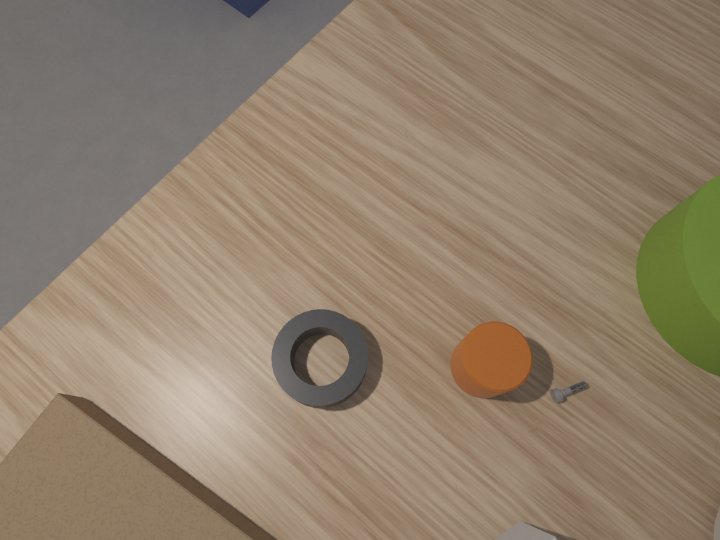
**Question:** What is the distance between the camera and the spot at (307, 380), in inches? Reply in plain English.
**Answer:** The depth of the spot at (307, 380) is 11.7 inches.

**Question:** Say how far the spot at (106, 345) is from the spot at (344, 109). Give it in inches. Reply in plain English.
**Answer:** The direct distance between the spot at (106, 345) and the spot at (344, 109) works out to 8.4 inches.

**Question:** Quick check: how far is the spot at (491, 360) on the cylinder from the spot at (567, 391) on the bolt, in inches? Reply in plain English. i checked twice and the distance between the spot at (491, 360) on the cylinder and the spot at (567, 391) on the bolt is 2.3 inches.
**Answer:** The segment joining the spot at (491, 360) on the cylinder and the spot at (567, 391) on the bolt has a length of 2.3 inches.

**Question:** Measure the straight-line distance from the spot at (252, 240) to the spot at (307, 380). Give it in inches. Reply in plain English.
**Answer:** In the real scene, the spot at (252, 240) and the spot at (307, 380) are separated by 3.7 inches, point to point.

